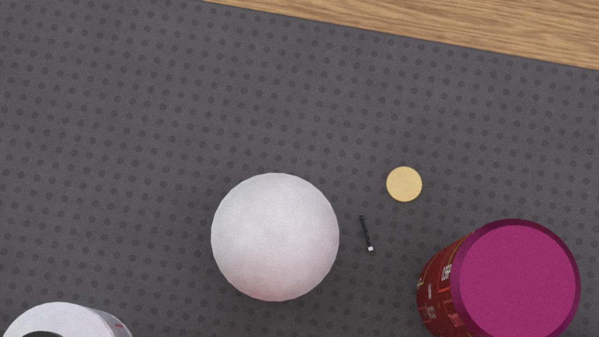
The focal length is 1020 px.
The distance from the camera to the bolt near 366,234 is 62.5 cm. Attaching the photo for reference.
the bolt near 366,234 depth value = 62.5 cm
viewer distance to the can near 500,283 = 50.4 cm
